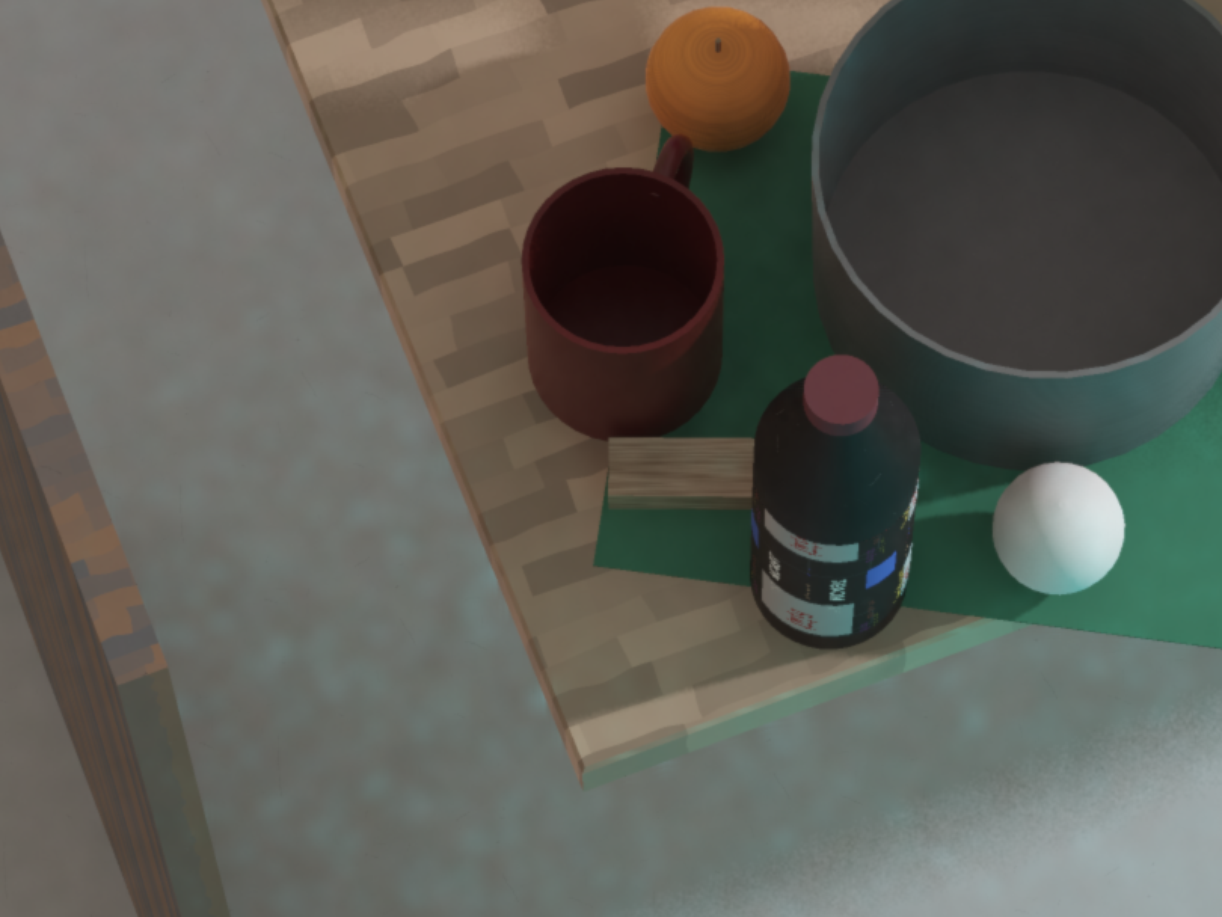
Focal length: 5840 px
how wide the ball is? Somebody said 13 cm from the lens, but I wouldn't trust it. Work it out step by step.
Distance: about 249.5 cm
Opposite edges: (993, 528), (1123, 528)
Size in the image = 1123 - 993 = 130 px
Actual size = distance * size in the image / focal length = 249.5 * 130 / 5840 = 5.6 cm
